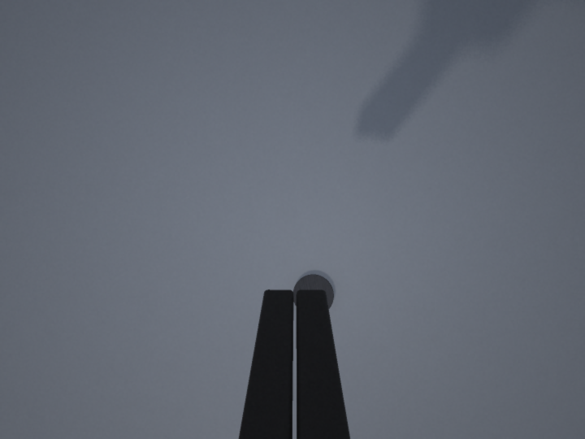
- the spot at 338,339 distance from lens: 0.171 m
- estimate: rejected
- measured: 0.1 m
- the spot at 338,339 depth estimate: 0.1 m
